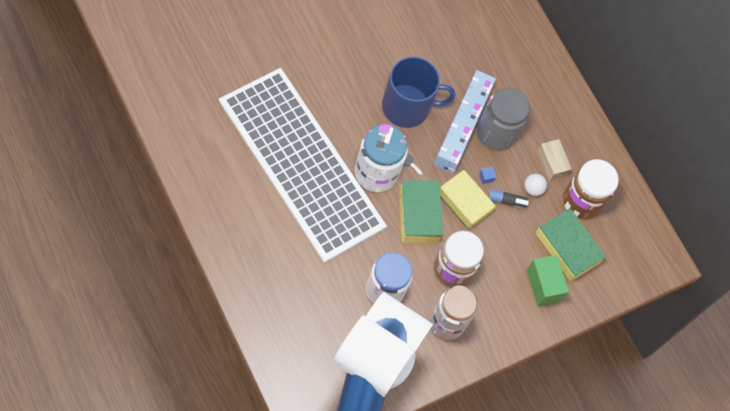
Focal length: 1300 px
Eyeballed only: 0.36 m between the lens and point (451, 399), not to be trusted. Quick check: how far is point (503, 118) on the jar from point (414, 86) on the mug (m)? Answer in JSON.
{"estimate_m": 0.21}

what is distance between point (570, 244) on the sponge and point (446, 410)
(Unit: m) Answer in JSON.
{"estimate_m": 0.84}

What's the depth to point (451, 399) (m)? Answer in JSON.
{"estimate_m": 3.01}

